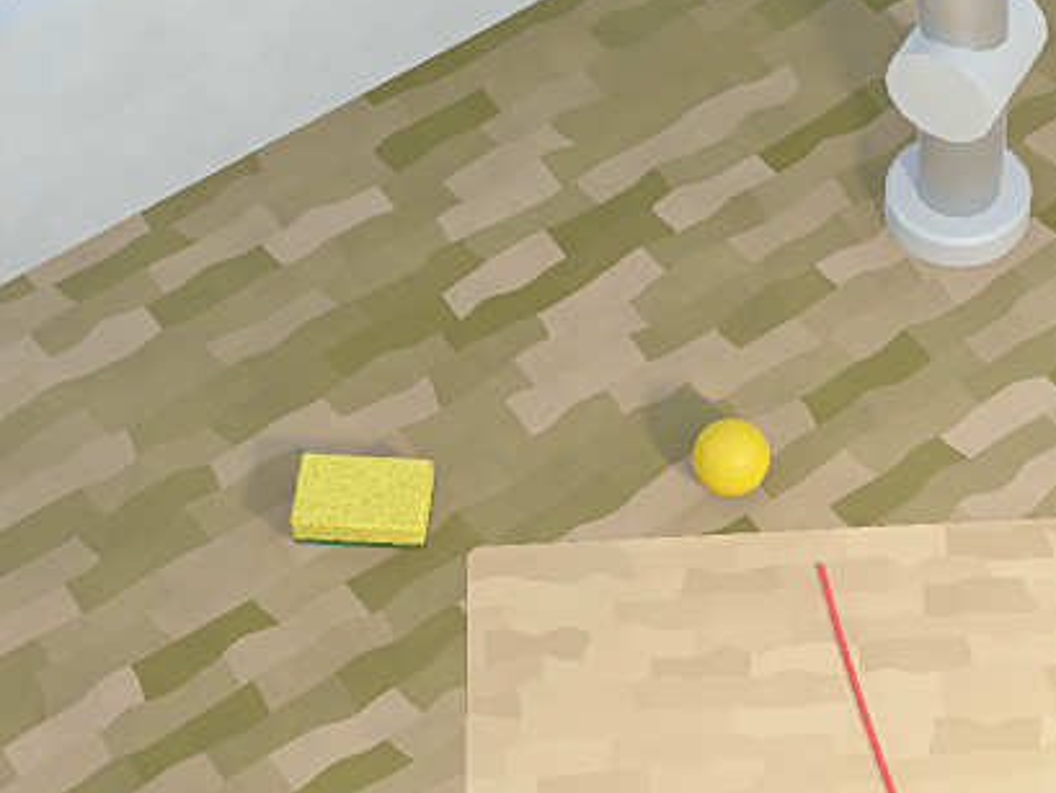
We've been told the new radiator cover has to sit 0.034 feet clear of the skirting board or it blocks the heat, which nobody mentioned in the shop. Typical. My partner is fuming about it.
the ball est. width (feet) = 0.2
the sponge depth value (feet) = 7.3
